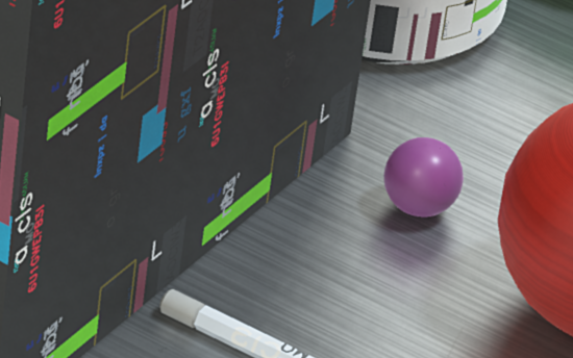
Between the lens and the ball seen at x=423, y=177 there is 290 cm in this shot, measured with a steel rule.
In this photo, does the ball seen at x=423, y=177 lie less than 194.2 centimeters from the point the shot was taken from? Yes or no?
No
